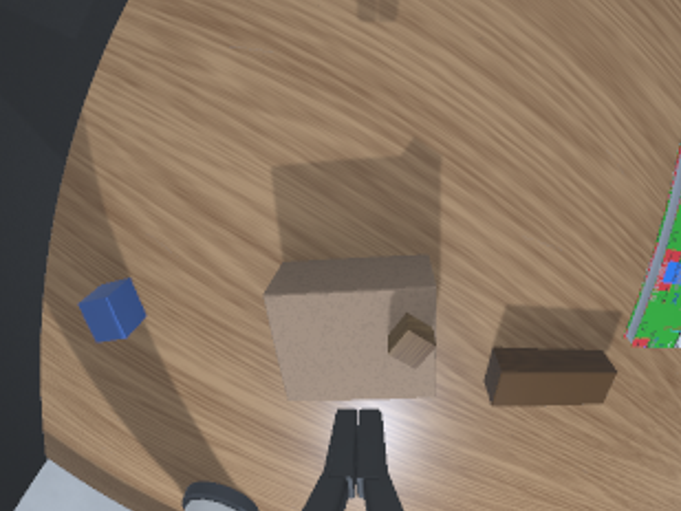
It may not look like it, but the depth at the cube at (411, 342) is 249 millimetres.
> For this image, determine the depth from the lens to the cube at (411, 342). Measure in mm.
249 millimetres
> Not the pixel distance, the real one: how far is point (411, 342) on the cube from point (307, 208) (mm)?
134 millimetres
